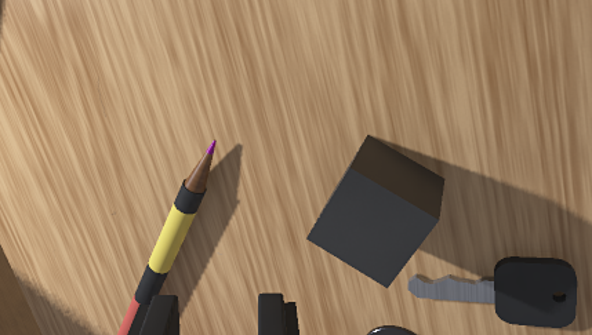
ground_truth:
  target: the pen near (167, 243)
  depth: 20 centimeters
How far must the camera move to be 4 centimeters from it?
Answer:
16 centimeters
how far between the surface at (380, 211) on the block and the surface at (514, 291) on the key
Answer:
approx. 5.8 centimeters
